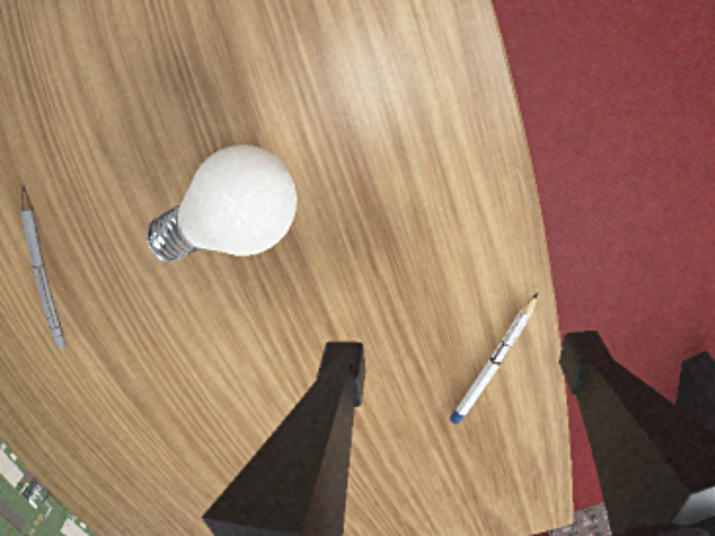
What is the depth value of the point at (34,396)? Around 373 mm.
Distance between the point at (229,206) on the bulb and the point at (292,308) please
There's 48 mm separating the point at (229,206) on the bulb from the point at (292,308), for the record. 48 mm
